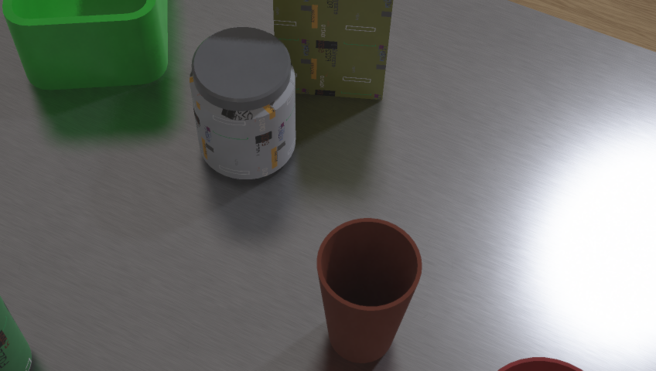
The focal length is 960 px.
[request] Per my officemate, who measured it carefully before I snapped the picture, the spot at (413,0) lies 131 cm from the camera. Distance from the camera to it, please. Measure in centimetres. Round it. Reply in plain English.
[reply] The depth is 131 cm.
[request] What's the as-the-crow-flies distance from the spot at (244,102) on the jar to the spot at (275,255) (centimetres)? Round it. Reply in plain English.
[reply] I get 18 cm.
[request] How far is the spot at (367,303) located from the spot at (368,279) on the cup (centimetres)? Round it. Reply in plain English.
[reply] I get 5 cm.
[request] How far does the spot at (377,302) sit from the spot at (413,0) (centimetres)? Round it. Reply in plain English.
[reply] Straight line: 47 cm.
